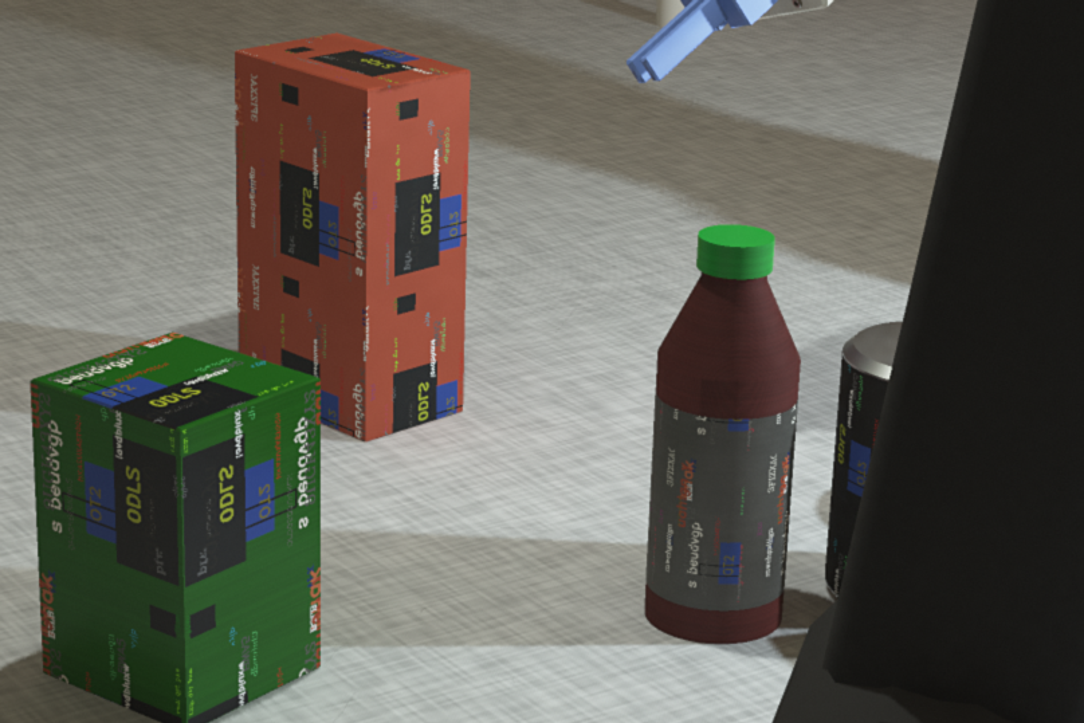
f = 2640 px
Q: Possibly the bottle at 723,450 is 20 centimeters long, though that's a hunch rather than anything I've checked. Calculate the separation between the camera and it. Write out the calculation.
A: Real size ~ 16.8 cm
Edge pixels: (710, 643), (737, 226)
Size in pixels = sqrt((737 - 710)**2 + (643 - 226)**2) = 418 px
Depth = focal length * real size / size in pixels = 2640 * 16.8 / 418 = 106.1 cm
